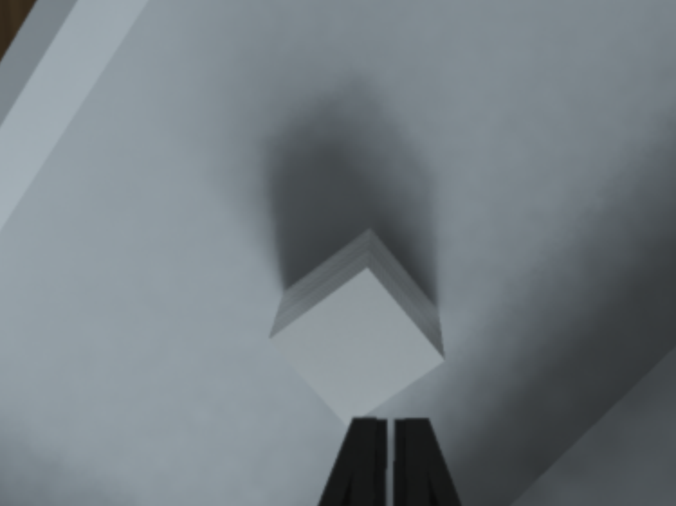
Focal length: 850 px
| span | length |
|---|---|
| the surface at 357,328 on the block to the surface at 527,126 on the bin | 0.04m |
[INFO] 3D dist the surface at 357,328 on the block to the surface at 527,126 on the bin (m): 0.04
